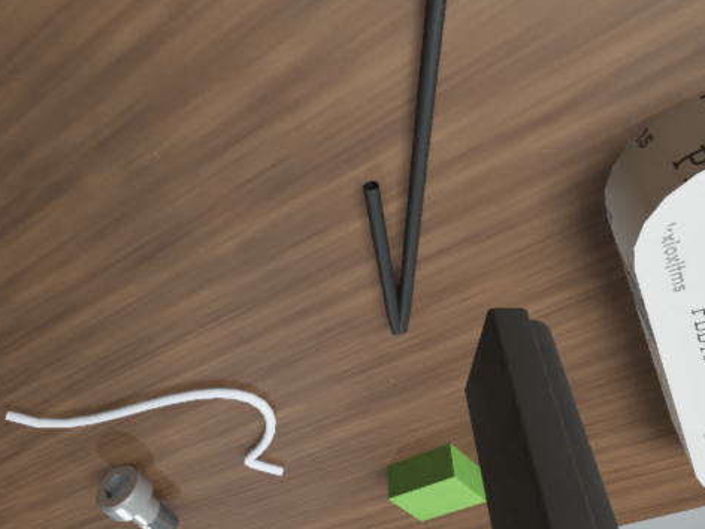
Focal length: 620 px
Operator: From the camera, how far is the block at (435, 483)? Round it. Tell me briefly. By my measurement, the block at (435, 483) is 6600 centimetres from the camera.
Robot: I think there's been a mix-up: it looks like 35 centimetres, not 6600 centimetres.
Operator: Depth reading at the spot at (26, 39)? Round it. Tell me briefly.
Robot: About 20 centimetres from the camera.
